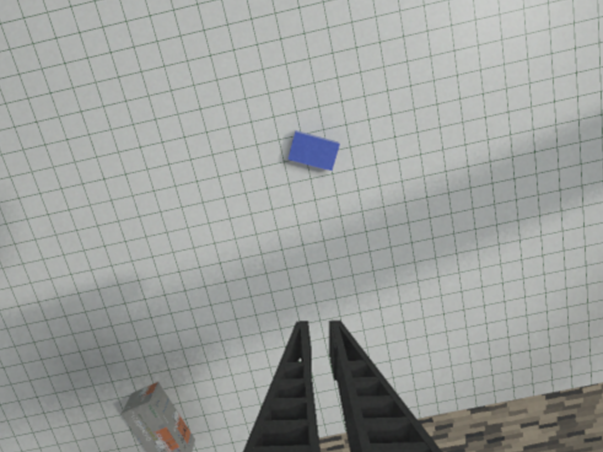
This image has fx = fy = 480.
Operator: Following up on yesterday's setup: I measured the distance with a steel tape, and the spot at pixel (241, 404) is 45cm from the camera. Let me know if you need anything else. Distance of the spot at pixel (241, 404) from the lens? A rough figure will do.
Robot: 45cm.
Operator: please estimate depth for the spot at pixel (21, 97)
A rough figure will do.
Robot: 37cm.
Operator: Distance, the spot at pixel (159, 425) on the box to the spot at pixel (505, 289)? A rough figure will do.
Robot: 33cm.
